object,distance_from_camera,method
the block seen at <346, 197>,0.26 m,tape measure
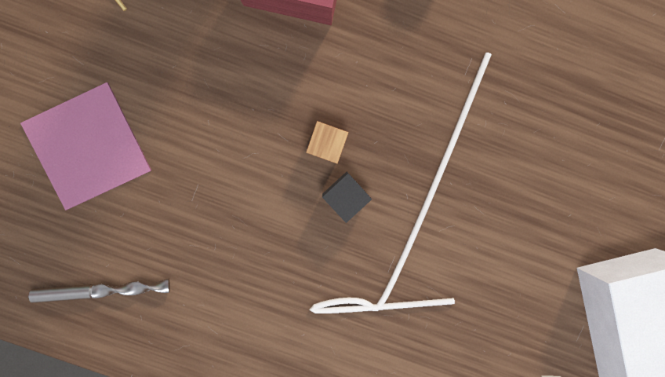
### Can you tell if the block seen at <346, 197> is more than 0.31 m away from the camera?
no

